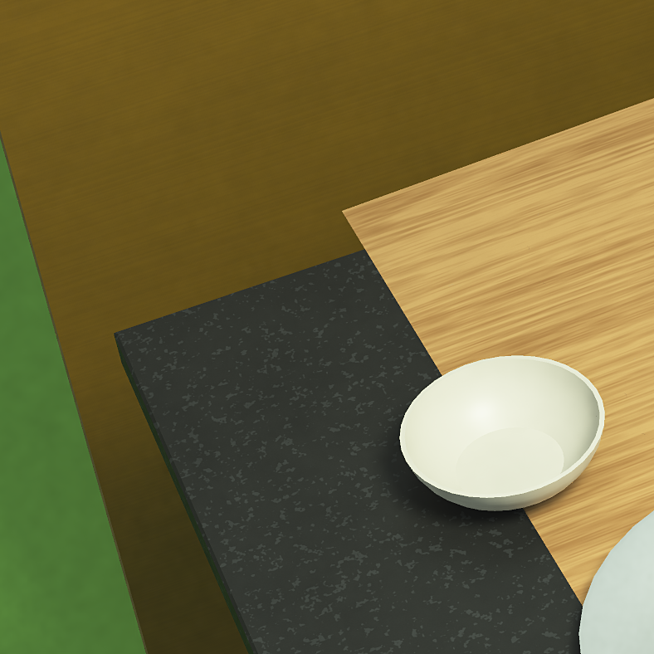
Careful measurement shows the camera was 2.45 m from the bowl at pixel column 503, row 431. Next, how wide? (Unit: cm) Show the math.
Distance = 245.0 cm (given)
Endpoints: (402, 451), (604, 415)
Apparent size = sqrt((604 - 402)^2 + (451 - 415)^2) = 205 px
Focal length ≈ 4140 px
Physical size = distance * apparent size / focal length = 245.0 * 205 / 4140 = 12.1 cm
